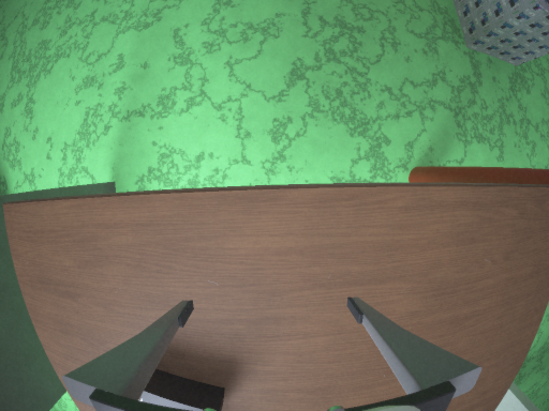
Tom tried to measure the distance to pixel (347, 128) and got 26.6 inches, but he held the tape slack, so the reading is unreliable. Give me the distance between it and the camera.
30.6 inches

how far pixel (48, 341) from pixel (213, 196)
14.4 inches

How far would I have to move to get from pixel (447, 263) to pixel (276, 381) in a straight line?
8.3 inches

